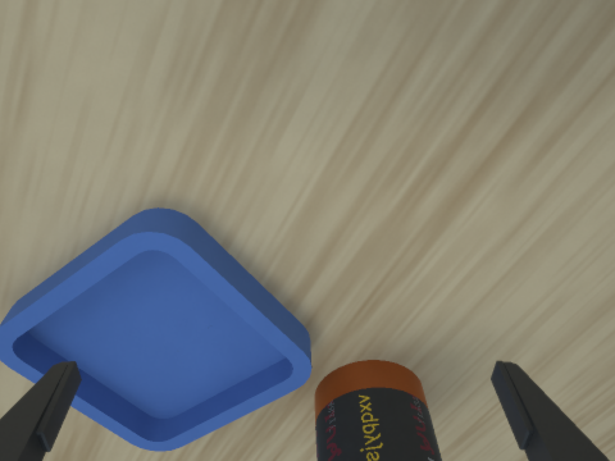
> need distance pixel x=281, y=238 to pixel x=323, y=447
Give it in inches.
3.5 inches
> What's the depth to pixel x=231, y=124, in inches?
6.4 inches
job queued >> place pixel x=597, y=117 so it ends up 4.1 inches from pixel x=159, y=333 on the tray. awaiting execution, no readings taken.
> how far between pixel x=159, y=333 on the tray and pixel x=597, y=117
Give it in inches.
7 inches
